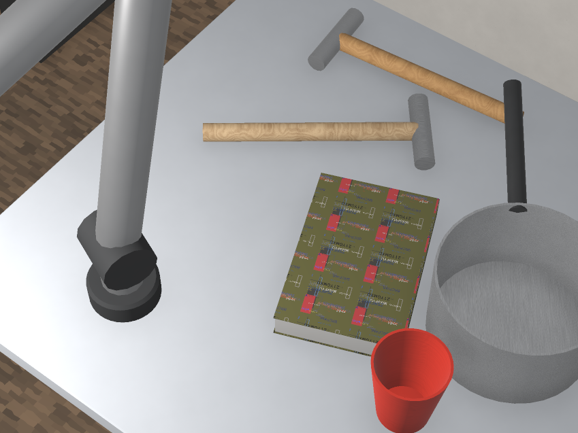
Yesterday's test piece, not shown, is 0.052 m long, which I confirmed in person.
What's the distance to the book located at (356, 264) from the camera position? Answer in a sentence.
Along the camera's viewing axis, the book located at (356, 264) is 1.37 m out.
